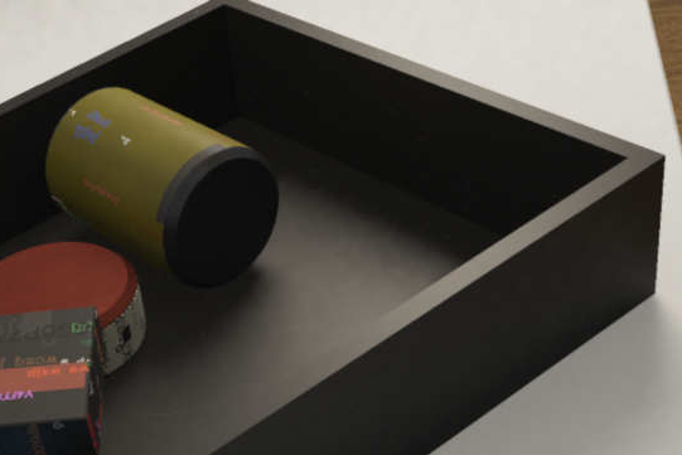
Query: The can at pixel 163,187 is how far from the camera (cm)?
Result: Along the camera's viewing axis, the can at pixel 163,187 is 70.1 centimeters out.
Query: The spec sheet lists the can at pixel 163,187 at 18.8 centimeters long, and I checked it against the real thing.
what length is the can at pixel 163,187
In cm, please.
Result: The true length of the can at pixel 163,187, not its pixel size, is 18.8 centimeters.
